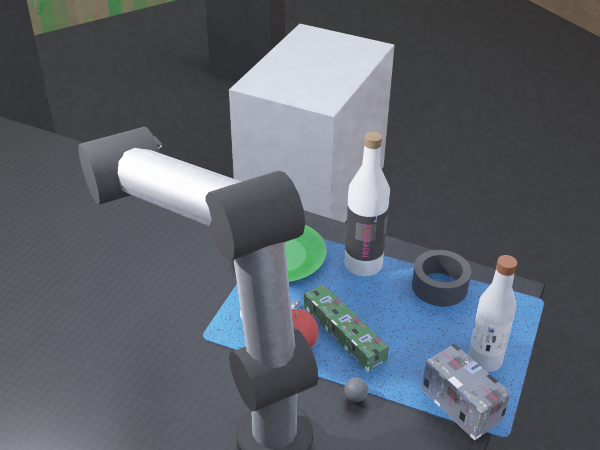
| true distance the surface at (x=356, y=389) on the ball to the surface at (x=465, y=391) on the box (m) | 0.18 |
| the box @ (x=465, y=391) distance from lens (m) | 1.29 |
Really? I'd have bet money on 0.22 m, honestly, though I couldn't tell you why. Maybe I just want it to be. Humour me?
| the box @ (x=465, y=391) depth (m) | 1.29 |
